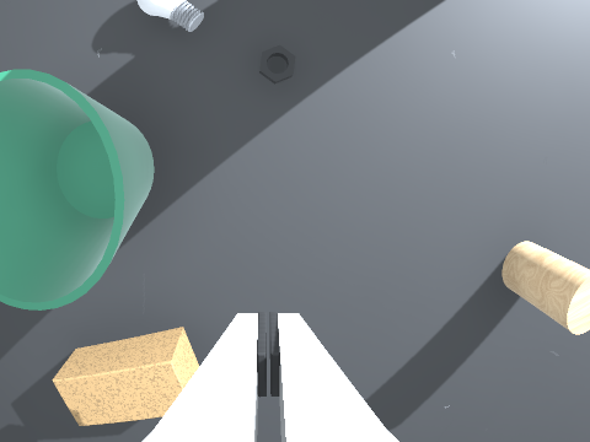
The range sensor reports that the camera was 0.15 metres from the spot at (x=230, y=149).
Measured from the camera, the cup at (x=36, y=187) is 0.127 metres away.
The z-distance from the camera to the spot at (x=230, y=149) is 0.15 metres.
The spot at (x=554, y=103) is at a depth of 0.159 metres.
